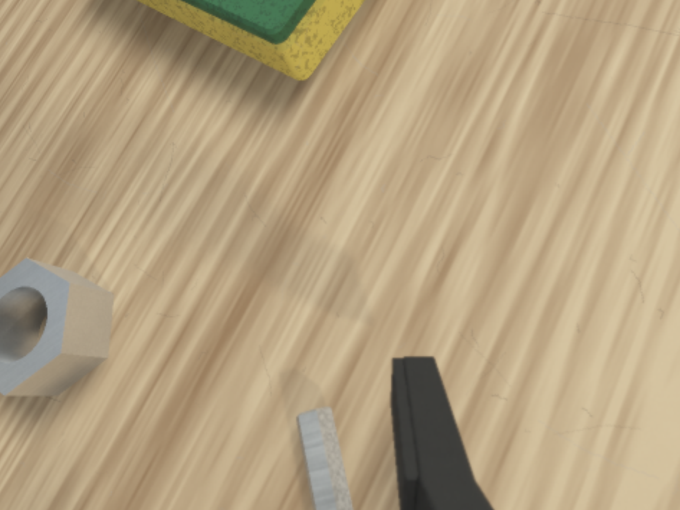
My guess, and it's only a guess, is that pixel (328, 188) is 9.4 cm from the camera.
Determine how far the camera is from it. About 14.3 cm.
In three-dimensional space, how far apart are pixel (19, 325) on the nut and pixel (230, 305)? About 6.5 cm.
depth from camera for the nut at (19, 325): About 15.4 cm.
